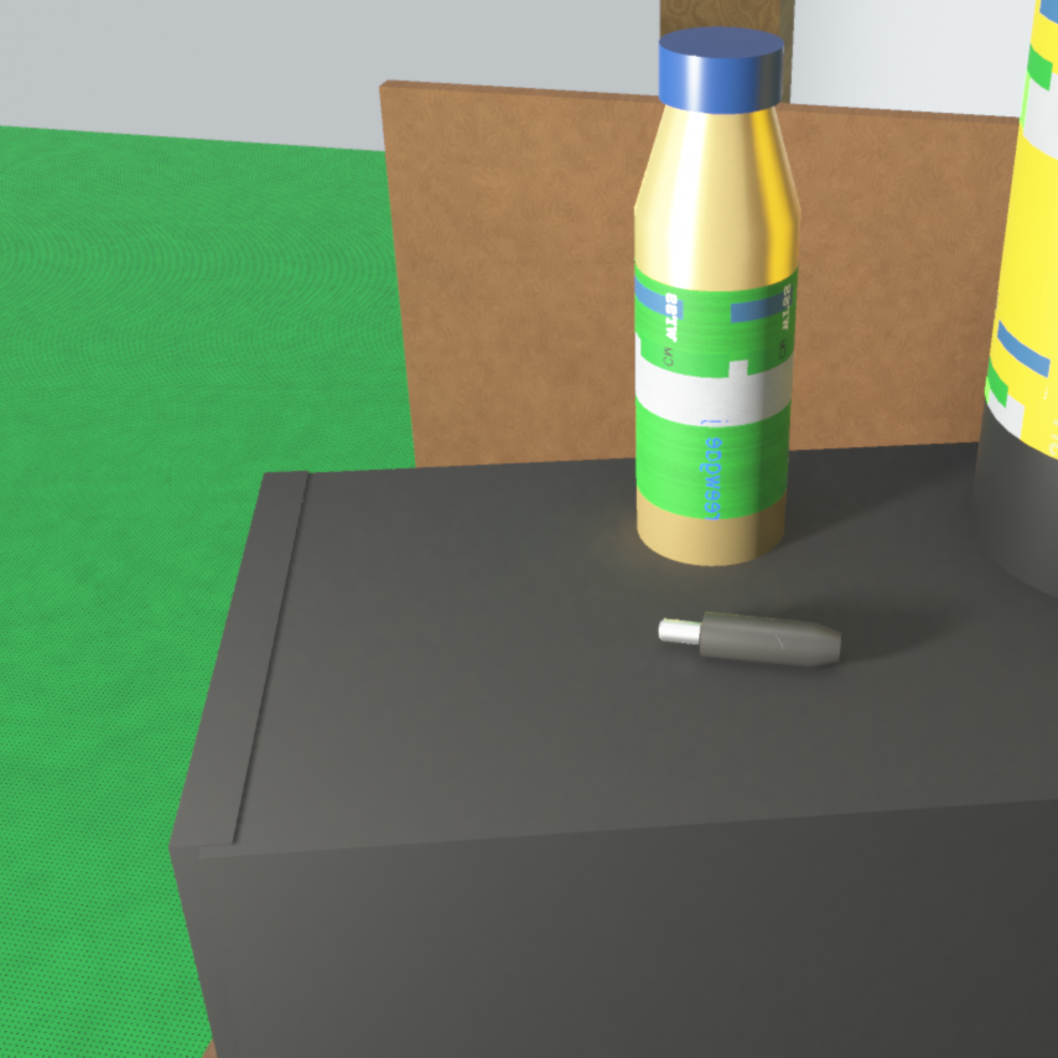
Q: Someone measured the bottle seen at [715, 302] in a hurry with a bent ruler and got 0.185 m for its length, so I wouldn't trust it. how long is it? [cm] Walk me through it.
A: Depth ≈ 38.5 cm
Endpoints: (717, 27), (717, 565)
Apparent size = 565 − 27 = 538 px
Focal length ≈ 1500 px
Real size = depth × apparent size ÷ focal length = 38.5 × 538 ÷ 1500 = 13.8 cm
